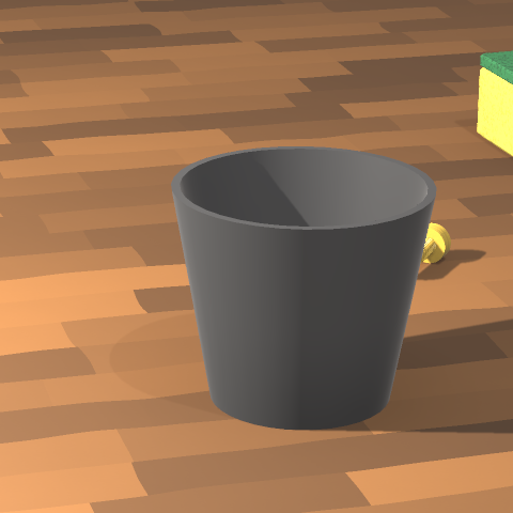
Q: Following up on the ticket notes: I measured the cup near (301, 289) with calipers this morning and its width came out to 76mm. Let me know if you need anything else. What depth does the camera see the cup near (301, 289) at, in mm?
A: around 774mm
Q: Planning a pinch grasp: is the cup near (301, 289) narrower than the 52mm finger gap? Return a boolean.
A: false
